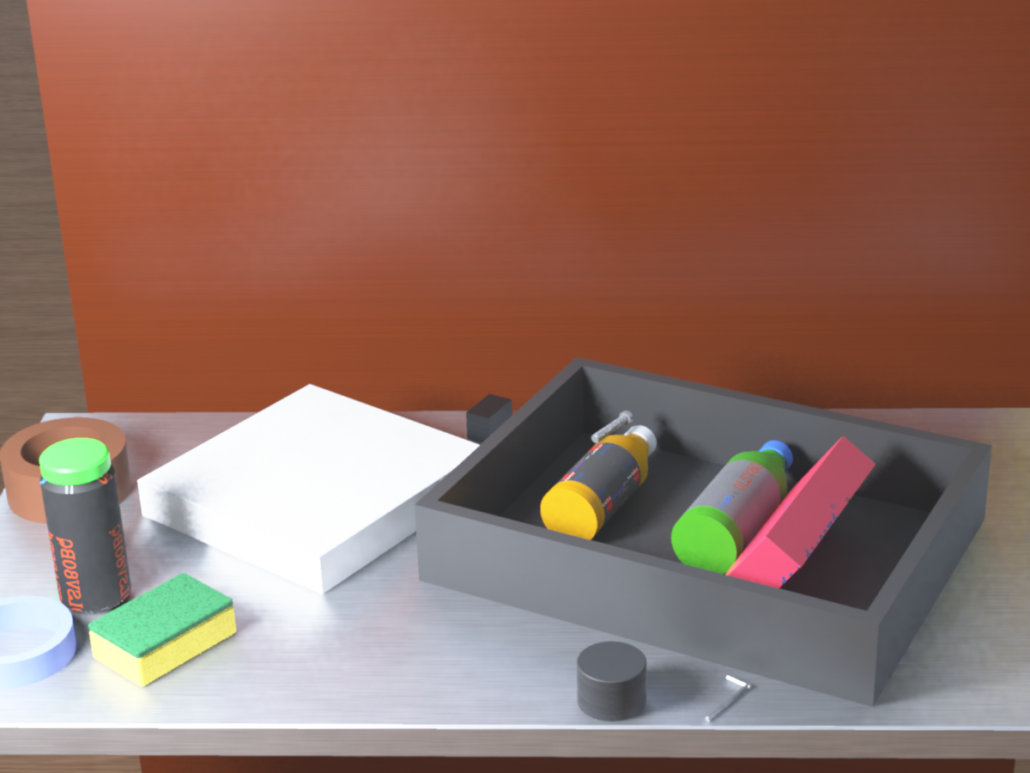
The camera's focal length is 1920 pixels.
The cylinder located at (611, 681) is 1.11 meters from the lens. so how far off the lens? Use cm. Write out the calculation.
Distance ≈ 111.0 cm (given)
Answer: 111.0 cm
